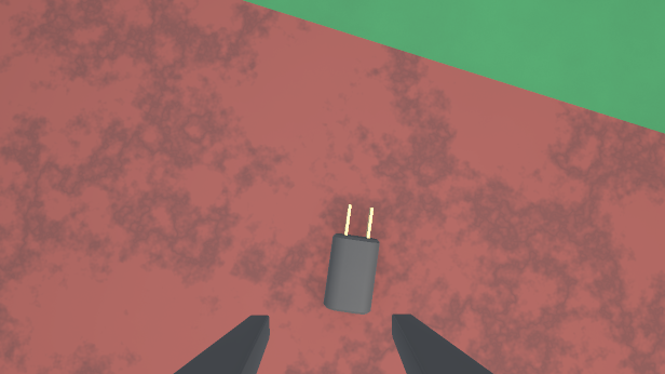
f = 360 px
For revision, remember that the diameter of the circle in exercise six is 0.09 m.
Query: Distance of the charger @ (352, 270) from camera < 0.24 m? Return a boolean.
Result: true
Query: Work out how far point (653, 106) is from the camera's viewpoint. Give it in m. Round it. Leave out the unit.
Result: 0.23
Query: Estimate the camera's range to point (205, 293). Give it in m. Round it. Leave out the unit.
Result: 0.22
